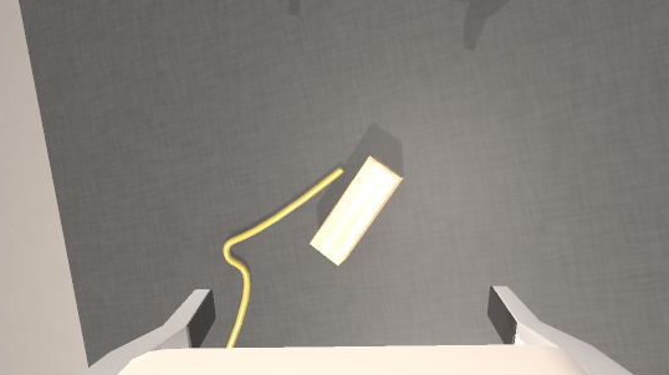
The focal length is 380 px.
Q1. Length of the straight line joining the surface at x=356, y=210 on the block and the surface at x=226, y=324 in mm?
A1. 144 mm

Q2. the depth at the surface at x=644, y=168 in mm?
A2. 211 mm

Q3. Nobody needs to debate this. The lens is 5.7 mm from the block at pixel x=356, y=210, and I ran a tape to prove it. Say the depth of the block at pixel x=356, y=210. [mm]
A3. I think there's been a mix-up: it looks like 238 mm, not 5.7 mm.

